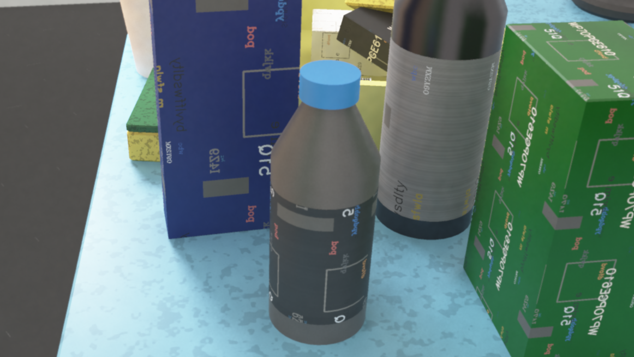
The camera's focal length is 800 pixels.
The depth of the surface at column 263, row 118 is 49.7 cm.
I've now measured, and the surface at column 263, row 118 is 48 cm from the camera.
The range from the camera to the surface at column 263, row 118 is 48 cm.
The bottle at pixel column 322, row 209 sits 38.6 cm from the camera.
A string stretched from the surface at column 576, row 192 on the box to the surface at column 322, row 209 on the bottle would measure 11.7 cm.
